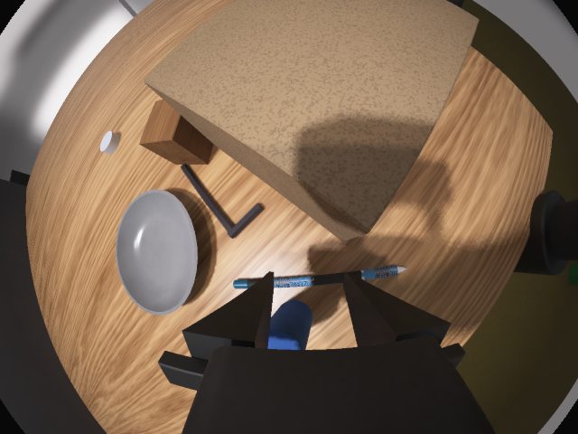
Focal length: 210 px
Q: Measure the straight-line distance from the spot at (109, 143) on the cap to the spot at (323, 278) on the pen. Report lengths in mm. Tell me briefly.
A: Somewhere around 303 mm.
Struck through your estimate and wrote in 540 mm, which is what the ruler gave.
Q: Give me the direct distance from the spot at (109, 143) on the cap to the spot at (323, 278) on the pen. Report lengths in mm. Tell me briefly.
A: You said it's 540 mm.
